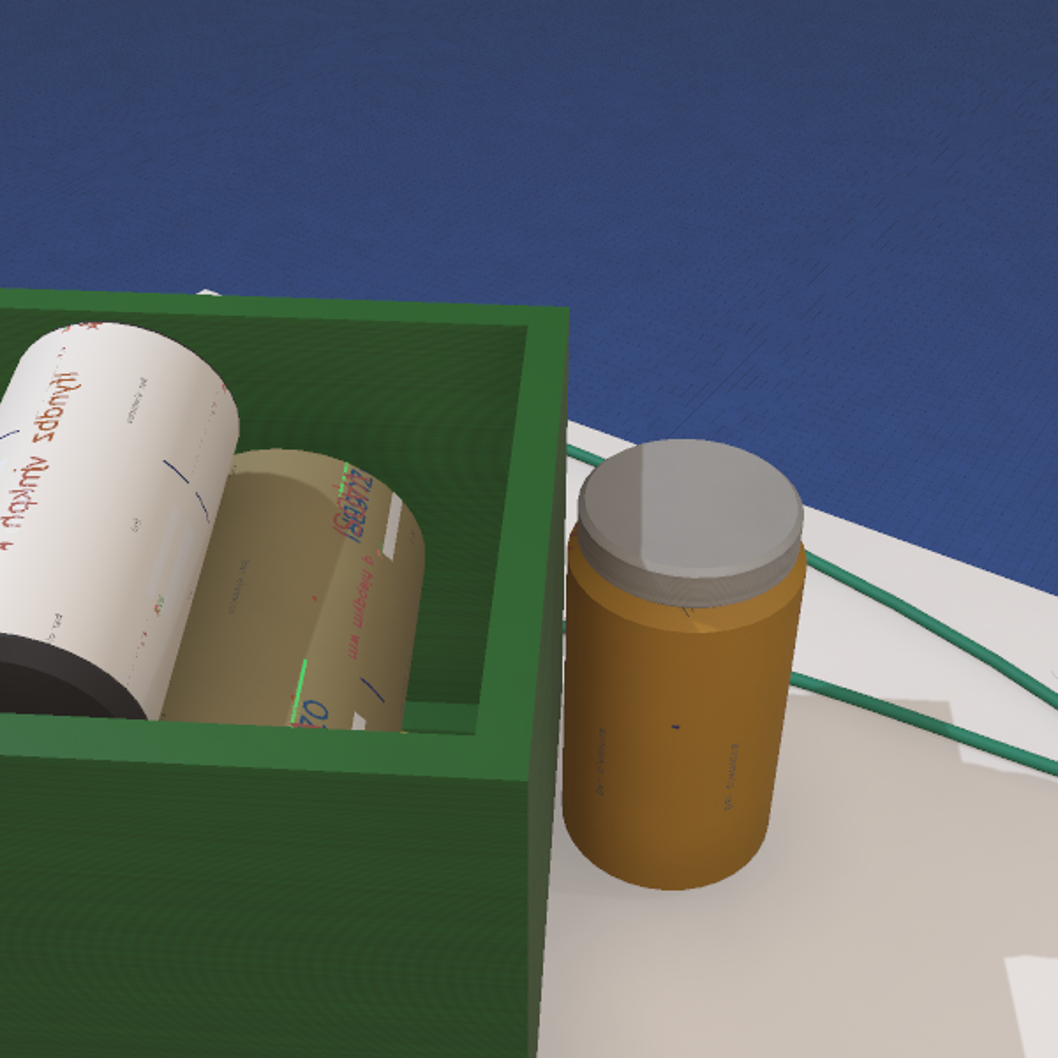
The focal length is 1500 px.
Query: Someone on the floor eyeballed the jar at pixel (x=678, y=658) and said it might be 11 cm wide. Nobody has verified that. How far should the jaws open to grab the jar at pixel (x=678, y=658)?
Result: Around 6.9 cm across.
